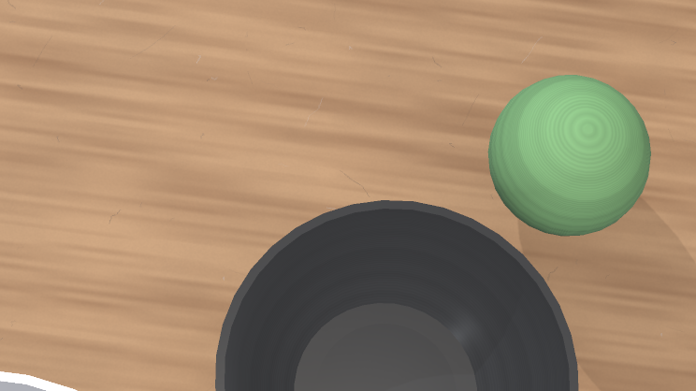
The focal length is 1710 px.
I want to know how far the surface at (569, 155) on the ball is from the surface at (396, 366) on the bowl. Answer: about 0.096m
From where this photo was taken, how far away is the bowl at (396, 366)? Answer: about 0.597m
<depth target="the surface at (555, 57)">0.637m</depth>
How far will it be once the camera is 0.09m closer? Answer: 0.547m
